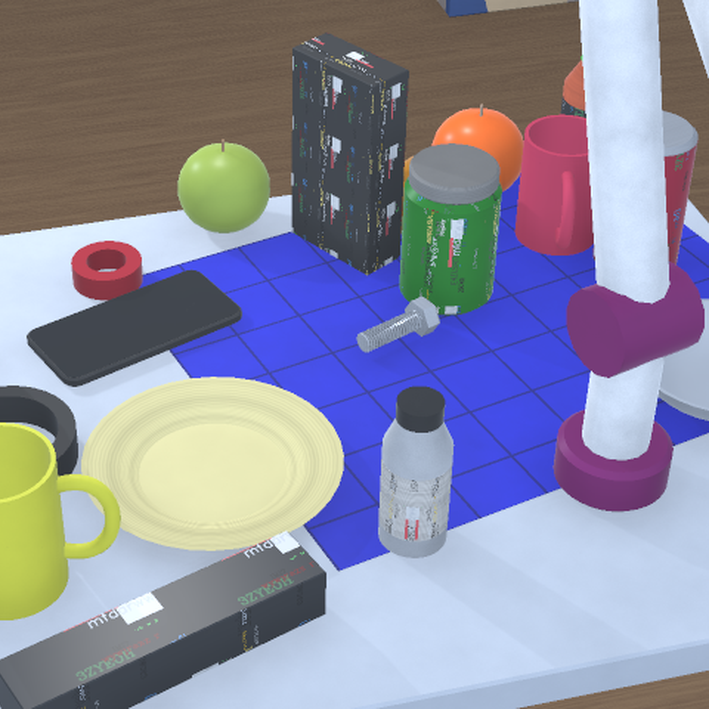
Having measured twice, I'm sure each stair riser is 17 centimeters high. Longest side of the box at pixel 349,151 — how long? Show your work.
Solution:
Distance ≈ 130.0 cm
Edge pixels: (350, 43), (350, 265)
Size in the image = 265 - 43 = 222 px
Focal length ≈ 1660 px
Physical size = distance × size in the image / focal length = 130.0 × 222 / 1660 = 17.4 cm
